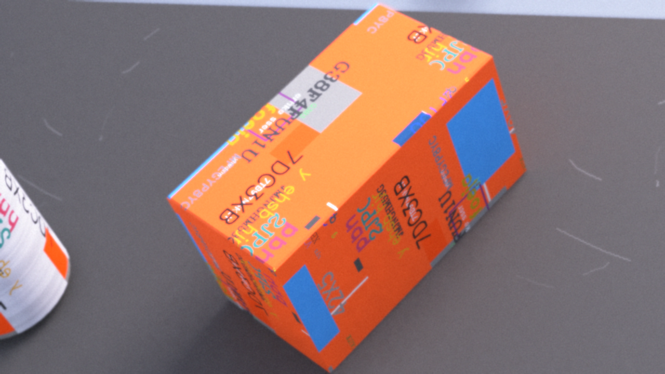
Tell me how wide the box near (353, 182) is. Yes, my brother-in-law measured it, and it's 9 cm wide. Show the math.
True size ≈ 9.0 cm (given)
Answer: 9.0 cm
